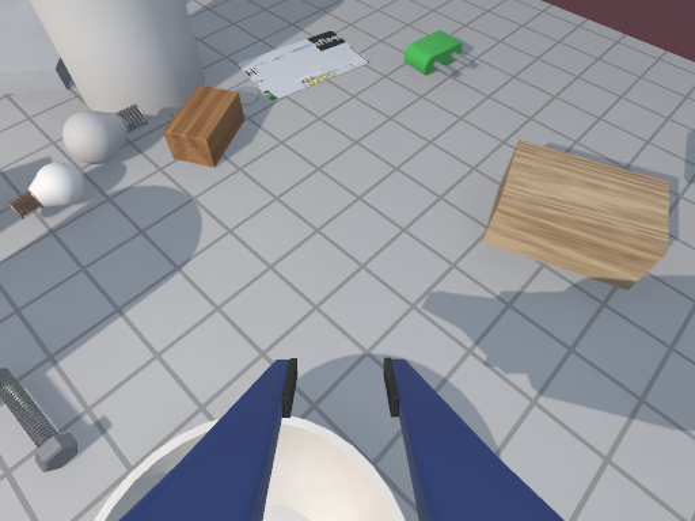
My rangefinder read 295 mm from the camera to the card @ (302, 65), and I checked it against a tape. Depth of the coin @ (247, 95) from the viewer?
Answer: 274 mm.
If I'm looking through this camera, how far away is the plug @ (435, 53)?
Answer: 282 mm.
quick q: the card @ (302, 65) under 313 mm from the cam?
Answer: Yes.
